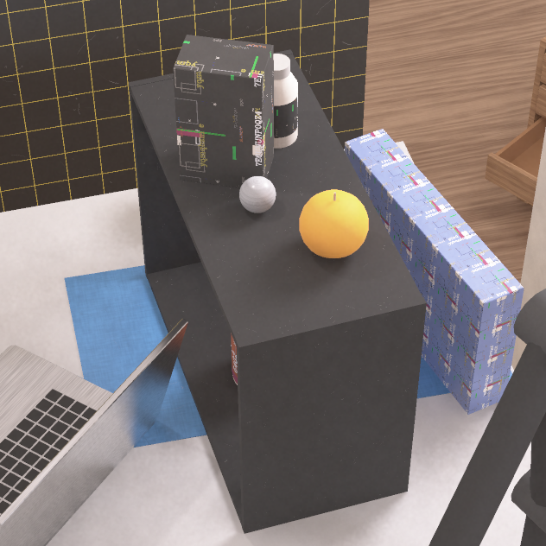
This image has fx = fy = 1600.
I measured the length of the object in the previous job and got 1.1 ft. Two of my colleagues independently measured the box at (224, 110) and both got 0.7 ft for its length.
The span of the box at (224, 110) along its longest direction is 0.7 ft.
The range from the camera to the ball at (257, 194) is 7.4 ft.
